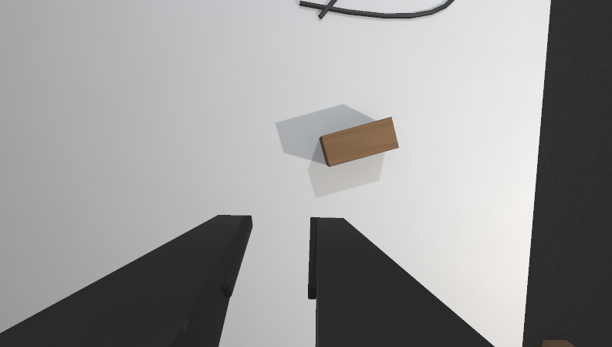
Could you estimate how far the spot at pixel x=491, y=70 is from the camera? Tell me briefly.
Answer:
0.369 metres or so.
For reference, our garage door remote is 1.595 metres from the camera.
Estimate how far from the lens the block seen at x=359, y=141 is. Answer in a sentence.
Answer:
It's roughly 0.322 metres from the lens.
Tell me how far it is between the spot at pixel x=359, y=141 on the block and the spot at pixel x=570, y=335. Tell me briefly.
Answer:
roughly 1.547 metres
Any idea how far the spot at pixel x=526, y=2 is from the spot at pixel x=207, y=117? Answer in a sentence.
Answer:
That's roughly 0.464 metres.
